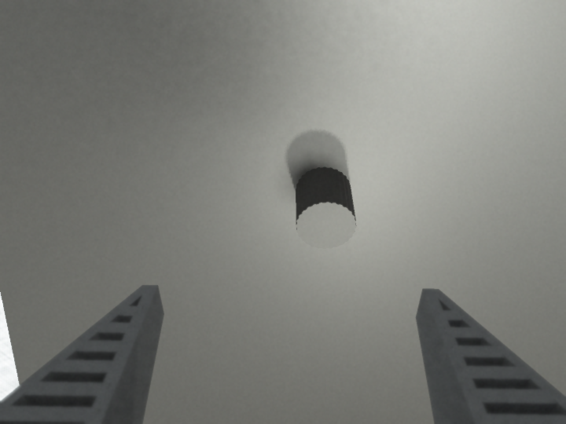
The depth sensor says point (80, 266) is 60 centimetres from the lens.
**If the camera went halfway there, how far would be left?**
Going by the figure you gave, it's 30 centimetres.

